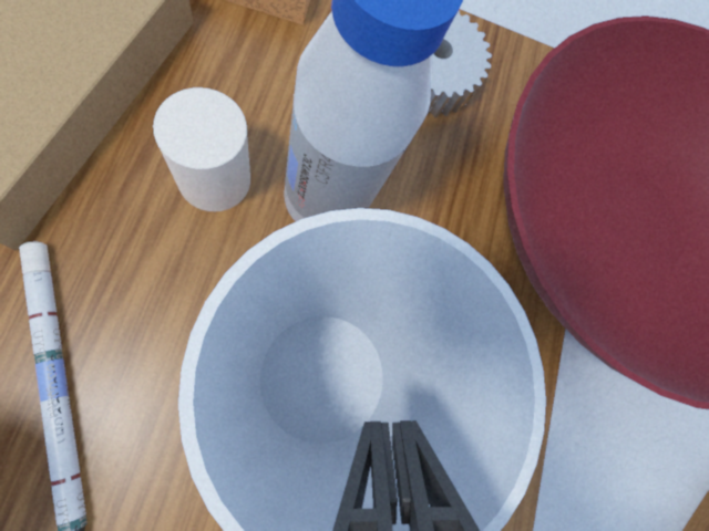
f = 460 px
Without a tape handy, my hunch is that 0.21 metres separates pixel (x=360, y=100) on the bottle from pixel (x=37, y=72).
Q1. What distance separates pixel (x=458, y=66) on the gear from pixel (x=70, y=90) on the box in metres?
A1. I'd say 0.186 metres.

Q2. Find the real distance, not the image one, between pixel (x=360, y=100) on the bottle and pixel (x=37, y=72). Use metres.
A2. roughly 0.155 metres

